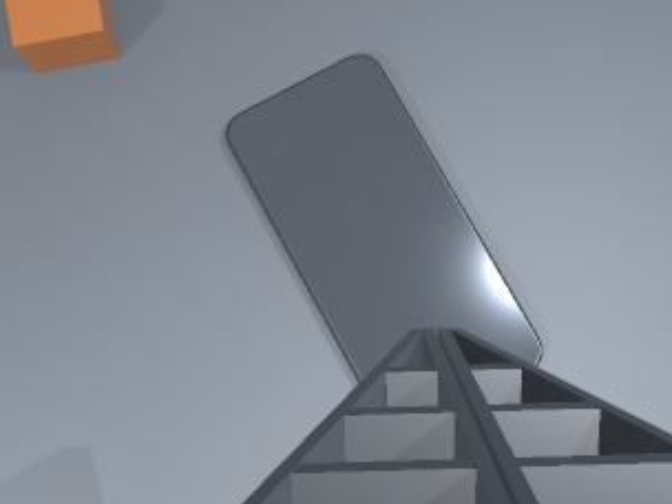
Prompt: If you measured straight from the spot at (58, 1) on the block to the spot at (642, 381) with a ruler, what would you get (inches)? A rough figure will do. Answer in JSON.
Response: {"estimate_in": 11}

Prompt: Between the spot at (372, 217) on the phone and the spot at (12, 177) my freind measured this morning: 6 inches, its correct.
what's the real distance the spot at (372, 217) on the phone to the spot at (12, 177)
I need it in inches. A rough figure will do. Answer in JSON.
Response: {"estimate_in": 6}

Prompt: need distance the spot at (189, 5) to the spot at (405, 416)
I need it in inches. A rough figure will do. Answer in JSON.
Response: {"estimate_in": 11}

